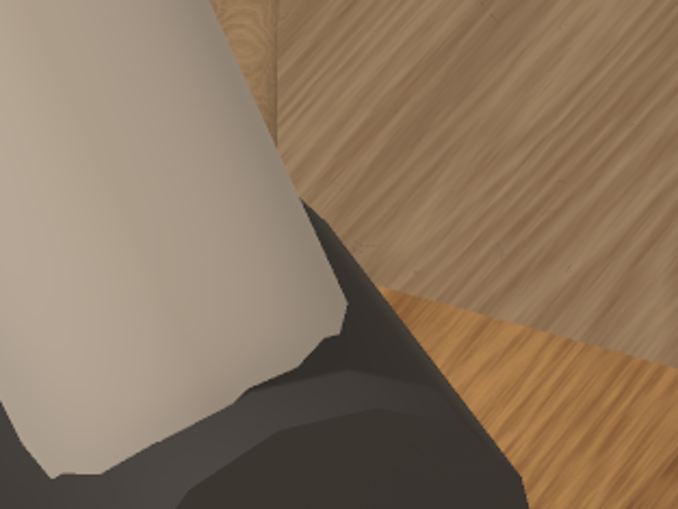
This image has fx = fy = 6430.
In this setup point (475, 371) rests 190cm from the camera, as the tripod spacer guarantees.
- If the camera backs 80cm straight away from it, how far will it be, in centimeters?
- 270cm
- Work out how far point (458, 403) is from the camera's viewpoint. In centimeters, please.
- approx. 140.1cm
